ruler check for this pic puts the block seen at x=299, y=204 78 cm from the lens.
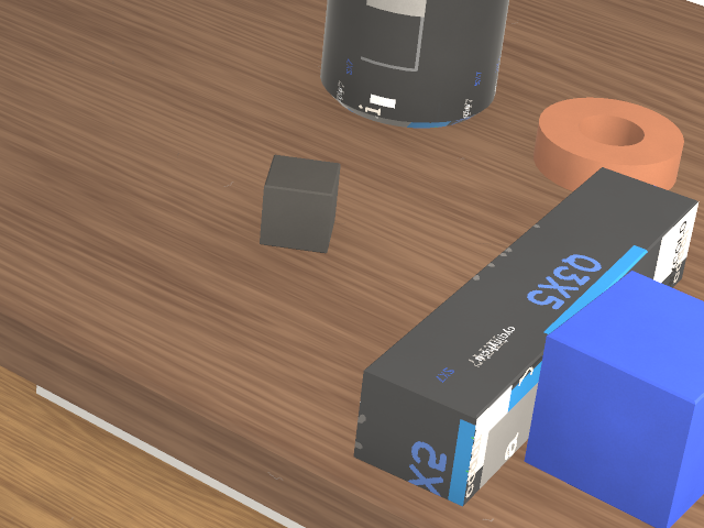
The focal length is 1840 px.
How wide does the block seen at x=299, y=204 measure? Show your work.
Depth = 78.0 cm (as stated)
Opposite edges: (263, 199), (335, 208)
Span in the image = √((335 − 263)² + (208 − 199)²) = 73 px
Real span = depth × span in the image / focal length = 78.0 × 73 / 1840 = 3.1 cm
